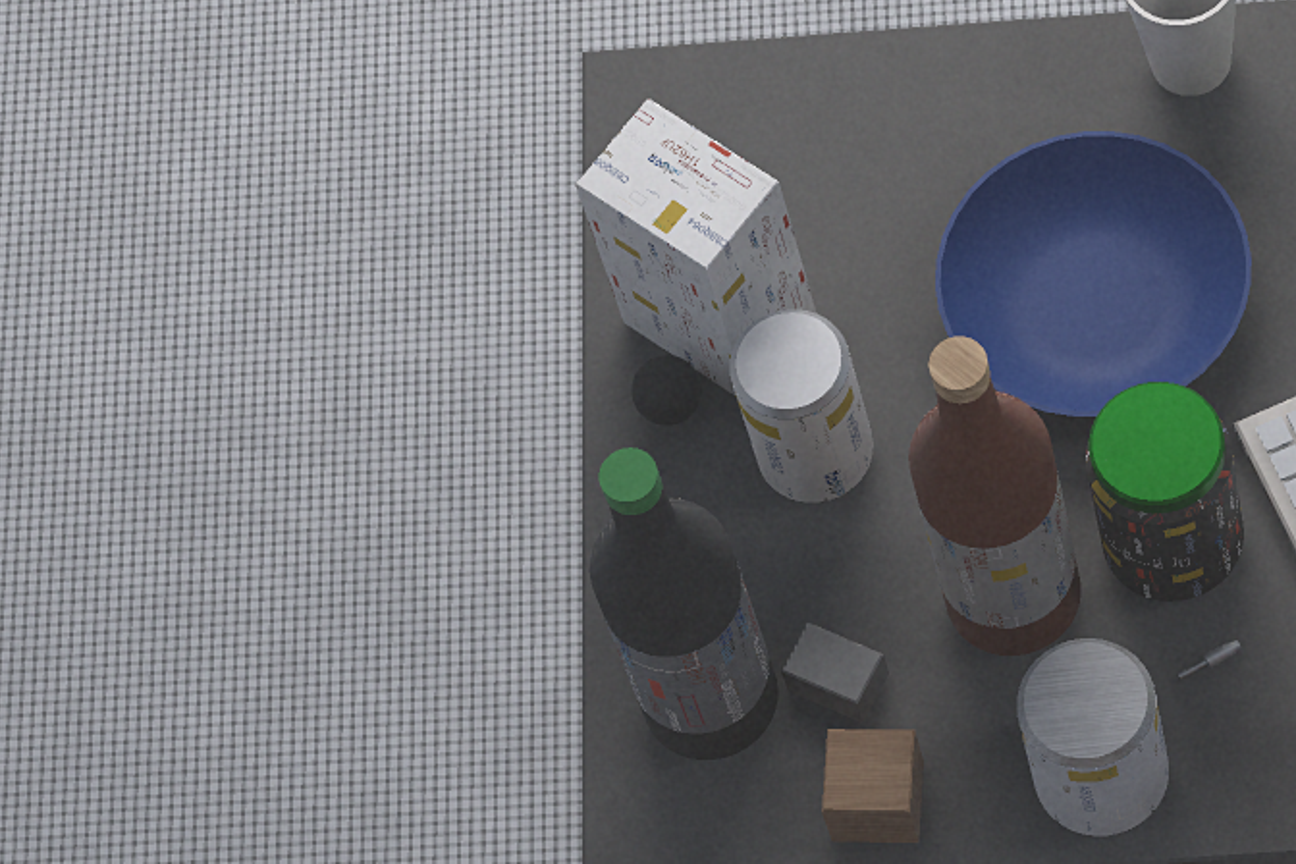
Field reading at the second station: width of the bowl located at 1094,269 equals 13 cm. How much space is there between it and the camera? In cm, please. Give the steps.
Physical size: about 13.0 cm (given)
Edges: (944, 320), (1240, 220)
Size in pixels = sqrt((1240 - 944)^2 + (320 - 220)^2) = 312 px
Focal length: about 5930 px
Distance from the camera = focal length * physical size / size in pixels = 5930 * 13.0 / 312 = 247.1 cm
